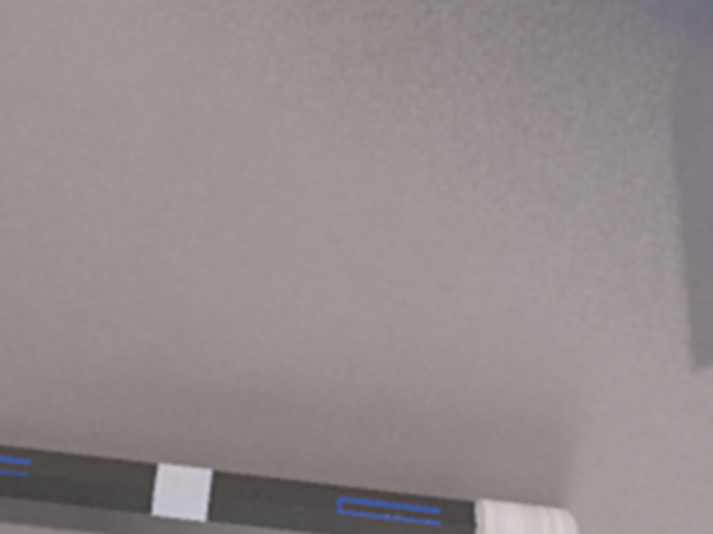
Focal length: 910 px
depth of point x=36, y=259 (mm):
116
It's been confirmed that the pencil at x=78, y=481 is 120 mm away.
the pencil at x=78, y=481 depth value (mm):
120
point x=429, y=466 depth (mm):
133
